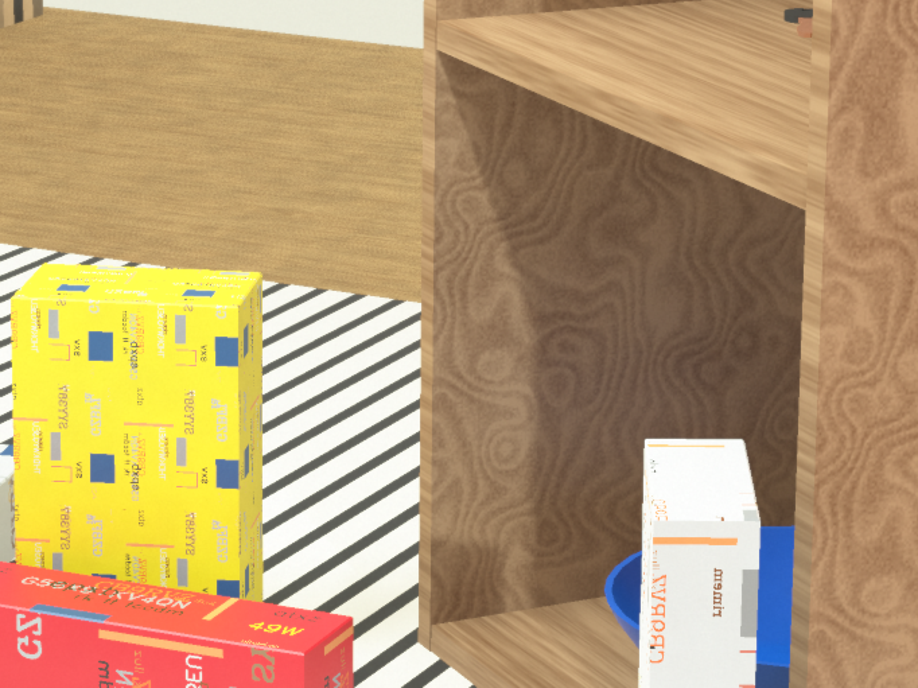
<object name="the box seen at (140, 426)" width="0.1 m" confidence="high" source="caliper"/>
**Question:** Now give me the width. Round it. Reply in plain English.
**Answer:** 0.1 m wide.

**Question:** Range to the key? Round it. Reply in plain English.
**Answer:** The camera is 1.4 m from the key.

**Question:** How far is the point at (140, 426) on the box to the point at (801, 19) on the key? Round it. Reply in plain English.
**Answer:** I get 0.3 m.

